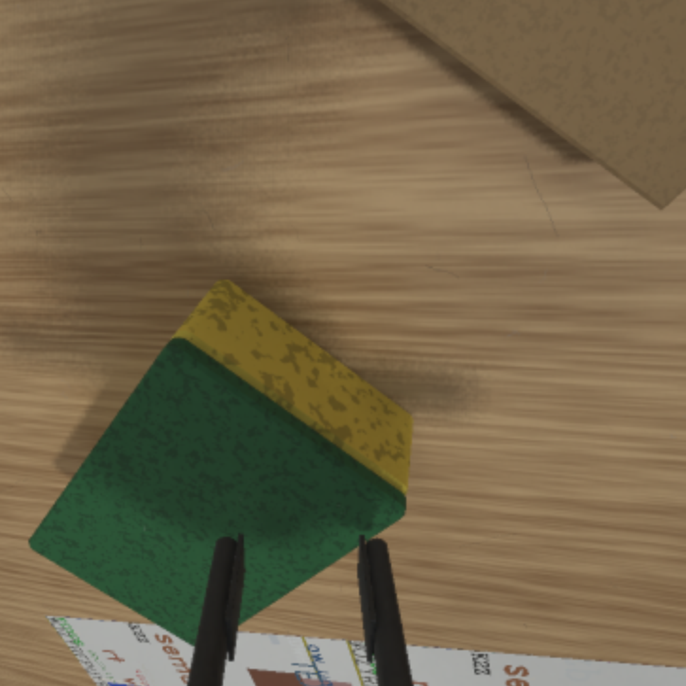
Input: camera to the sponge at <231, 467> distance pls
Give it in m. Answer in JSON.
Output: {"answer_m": 0.141}
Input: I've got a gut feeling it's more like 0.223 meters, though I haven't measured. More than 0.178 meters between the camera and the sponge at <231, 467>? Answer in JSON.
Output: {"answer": false}
